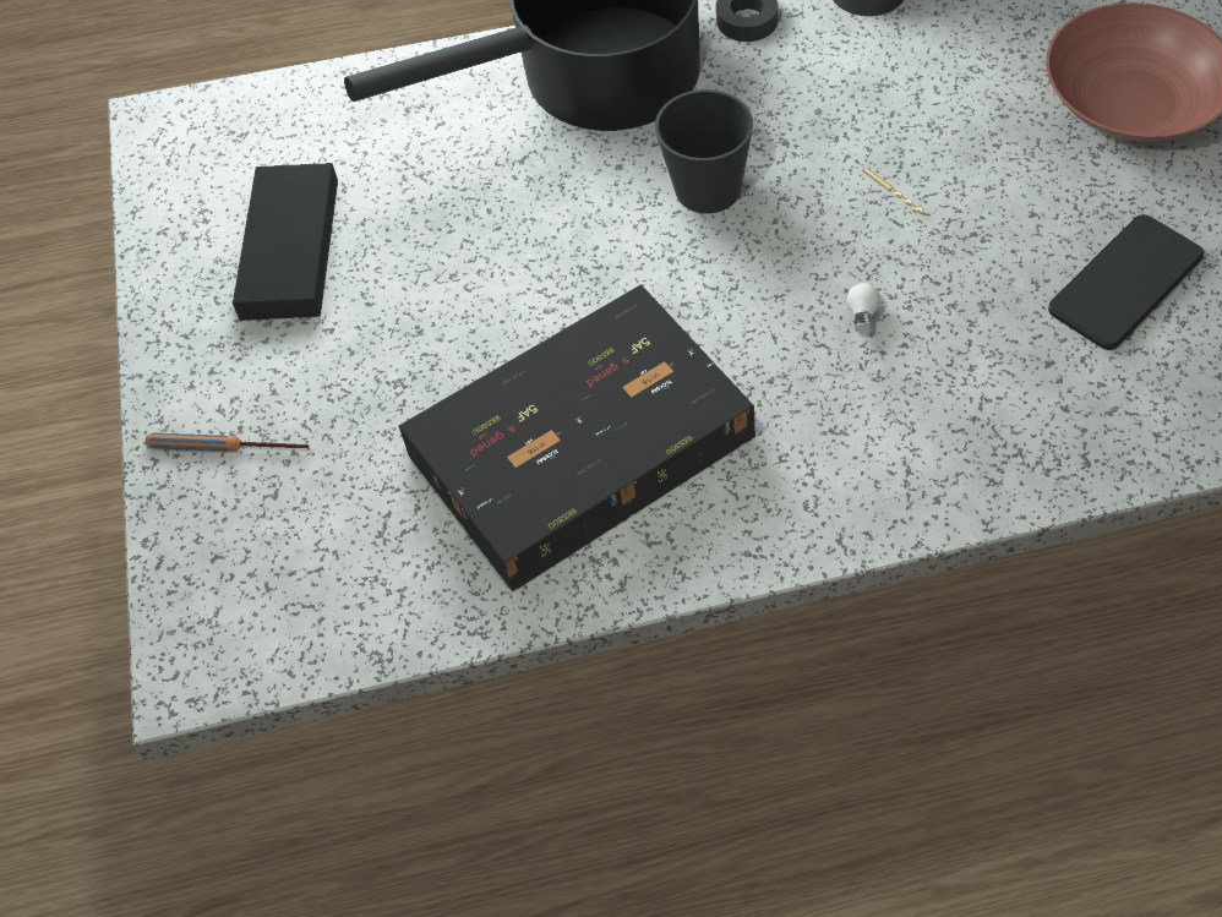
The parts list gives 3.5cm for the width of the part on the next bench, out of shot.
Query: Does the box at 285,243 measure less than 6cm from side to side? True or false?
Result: false
